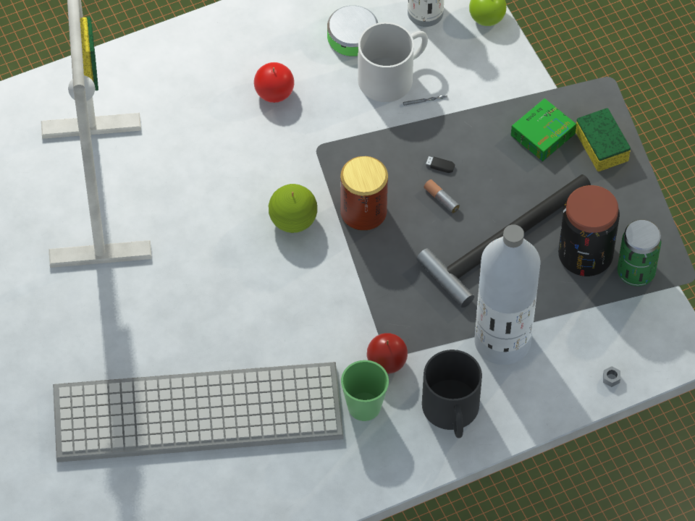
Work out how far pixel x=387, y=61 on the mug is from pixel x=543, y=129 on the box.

0.29 m.

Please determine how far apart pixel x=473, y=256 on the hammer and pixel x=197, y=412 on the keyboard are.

0.51 m.

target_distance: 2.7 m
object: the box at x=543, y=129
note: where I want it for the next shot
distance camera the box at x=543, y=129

4.63 m.

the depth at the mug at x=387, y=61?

4.73 m.

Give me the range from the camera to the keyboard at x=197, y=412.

4.37 m.

